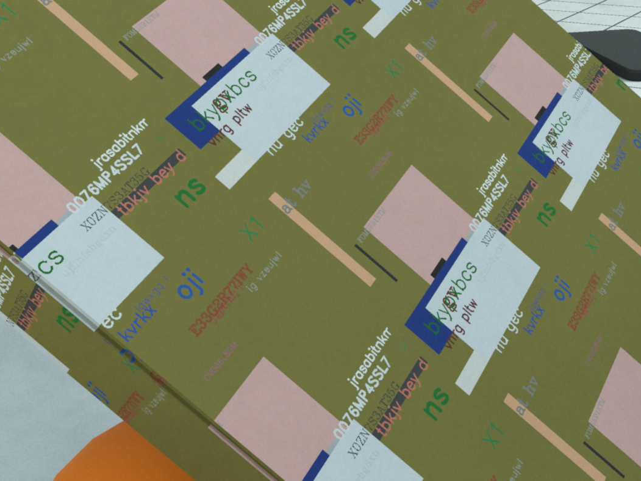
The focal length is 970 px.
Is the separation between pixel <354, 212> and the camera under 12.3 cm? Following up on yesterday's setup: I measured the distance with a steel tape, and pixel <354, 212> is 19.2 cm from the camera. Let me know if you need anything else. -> no
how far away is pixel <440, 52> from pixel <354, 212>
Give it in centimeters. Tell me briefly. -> It comes to 5.6 cm.
